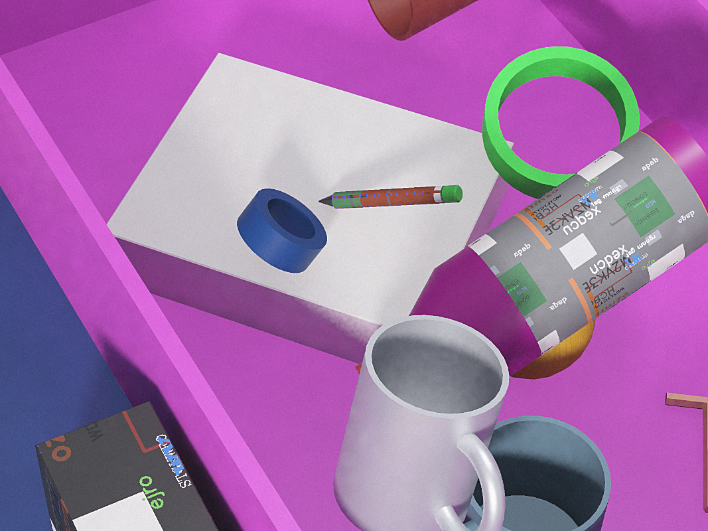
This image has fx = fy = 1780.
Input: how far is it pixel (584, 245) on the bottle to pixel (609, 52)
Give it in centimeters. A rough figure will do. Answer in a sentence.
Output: I'd say 30 centimeters.
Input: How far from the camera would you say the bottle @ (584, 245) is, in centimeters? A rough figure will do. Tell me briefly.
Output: 90 centimeters or so.
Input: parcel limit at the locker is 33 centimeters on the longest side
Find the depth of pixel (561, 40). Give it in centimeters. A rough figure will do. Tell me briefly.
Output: 120 centimeters or so.
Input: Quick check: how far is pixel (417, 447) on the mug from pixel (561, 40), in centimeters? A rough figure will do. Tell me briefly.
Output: Roughly 47 centimeters in a straight line.
